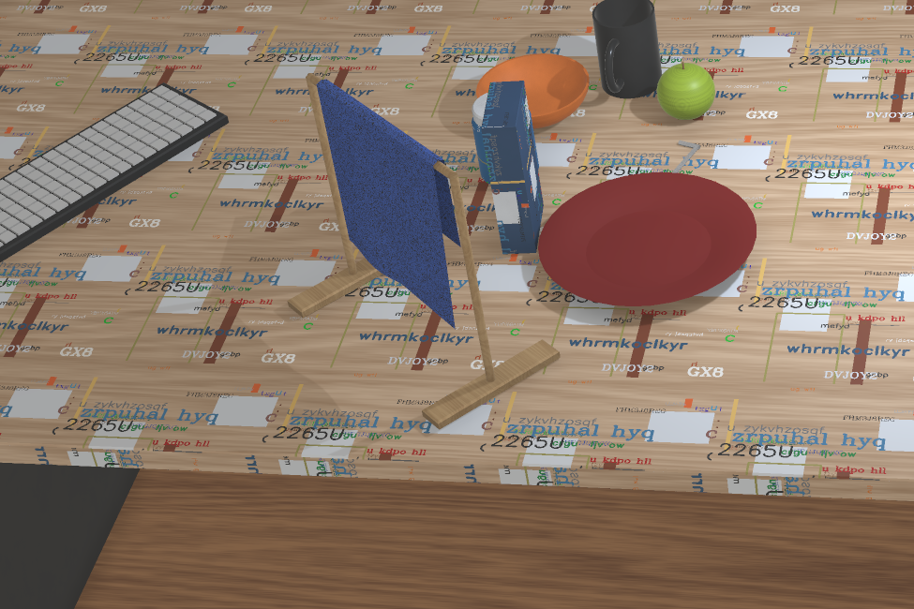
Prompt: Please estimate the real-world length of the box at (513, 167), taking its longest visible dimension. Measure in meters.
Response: approximately 0.2 meters

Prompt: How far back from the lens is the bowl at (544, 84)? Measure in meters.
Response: approximately 3 meters

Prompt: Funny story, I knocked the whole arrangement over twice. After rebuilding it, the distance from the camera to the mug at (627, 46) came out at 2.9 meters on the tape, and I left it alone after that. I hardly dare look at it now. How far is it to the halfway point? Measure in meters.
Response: 1.45 meters

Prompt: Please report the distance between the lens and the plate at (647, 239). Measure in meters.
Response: approximately 2.71 meters

